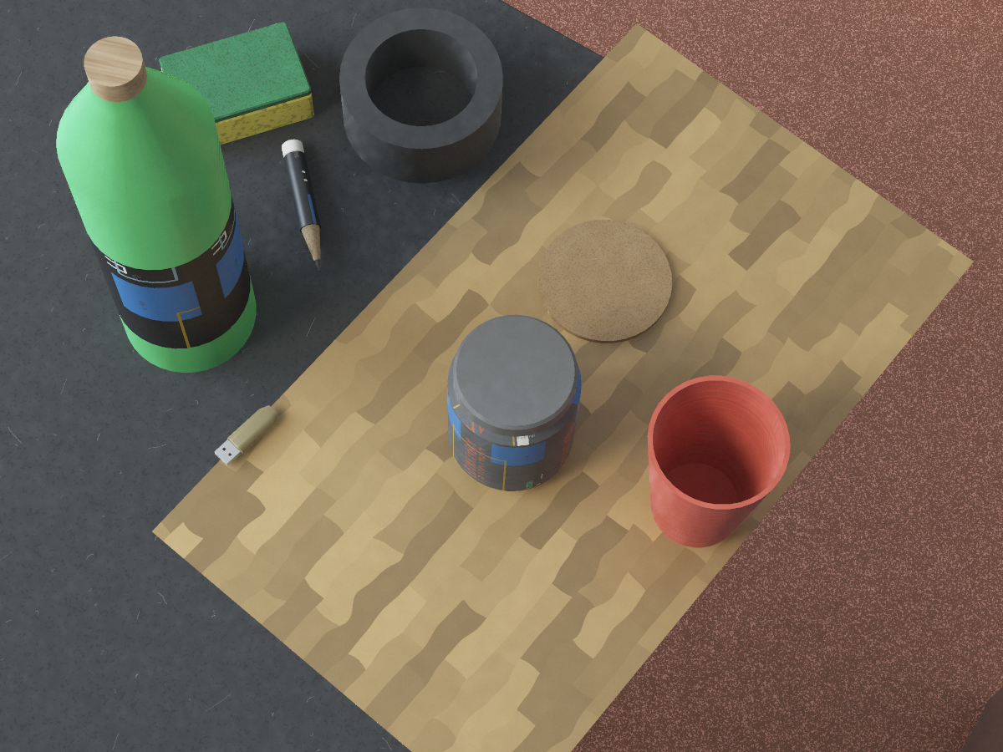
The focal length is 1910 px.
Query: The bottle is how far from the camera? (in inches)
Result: Roughly 41.1 in.
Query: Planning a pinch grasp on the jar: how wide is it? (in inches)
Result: Roughly 3.1 in.
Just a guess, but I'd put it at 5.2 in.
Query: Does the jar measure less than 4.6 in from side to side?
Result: Yes.
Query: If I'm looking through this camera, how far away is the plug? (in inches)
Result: Roughly 48.3 in.
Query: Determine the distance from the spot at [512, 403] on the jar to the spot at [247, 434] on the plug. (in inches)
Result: Roughly 7.7 in.
